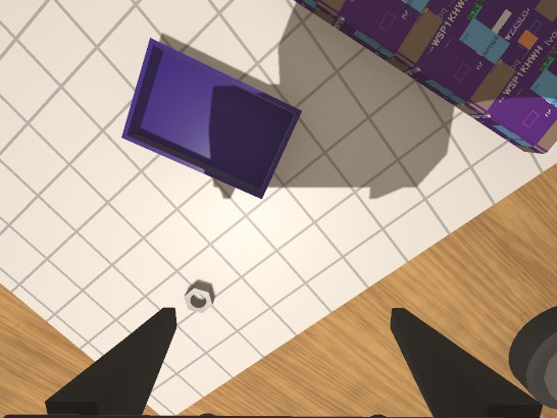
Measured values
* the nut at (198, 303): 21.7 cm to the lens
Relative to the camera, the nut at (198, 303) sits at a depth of 21.7 cm.
